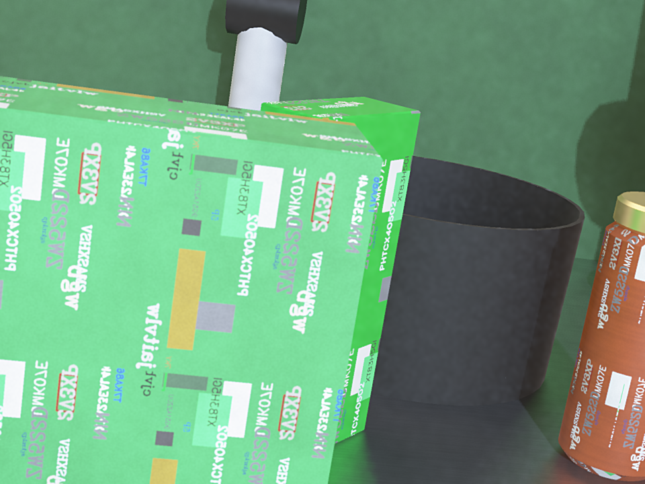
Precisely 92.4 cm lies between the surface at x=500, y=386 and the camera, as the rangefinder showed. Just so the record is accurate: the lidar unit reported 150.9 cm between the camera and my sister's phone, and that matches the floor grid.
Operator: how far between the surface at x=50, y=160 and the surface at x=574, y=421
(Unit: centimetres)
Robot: 49.1
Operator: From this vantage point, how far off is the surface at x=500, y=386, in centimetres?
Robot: 92.4
